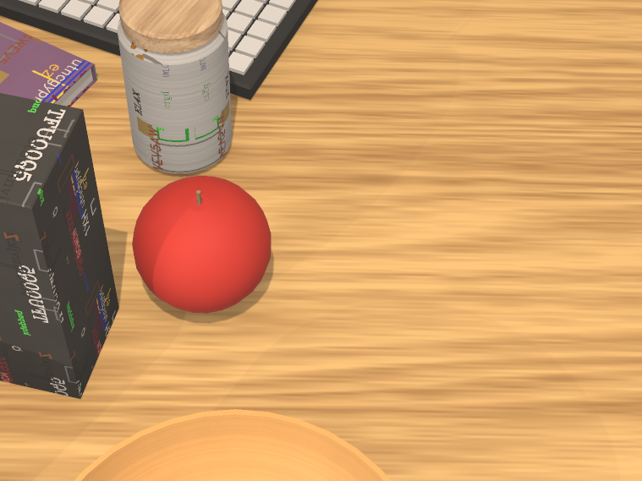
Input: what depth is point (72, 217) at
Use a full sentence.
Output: The scene depth at point (72, 217) is 58 cm.
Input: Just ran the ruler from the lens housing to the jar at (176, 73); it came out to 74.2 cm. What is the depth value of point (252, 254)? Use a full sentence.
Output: Point (252, 254) sits 70.8 cm from the camera.
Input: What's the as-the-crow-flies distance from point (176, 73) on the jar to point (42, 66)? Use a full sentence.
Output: Measured point to point, point (176, 73) on the jar and point (42, 66) are 17.1 cm apart.
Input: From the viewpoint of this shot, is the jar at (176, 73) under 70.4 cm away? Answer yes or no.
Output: no
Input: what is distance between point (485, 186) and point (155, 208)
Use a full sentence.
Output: As the crow flies, point (485, 186) to point (155, 208) is 25.4 cm.
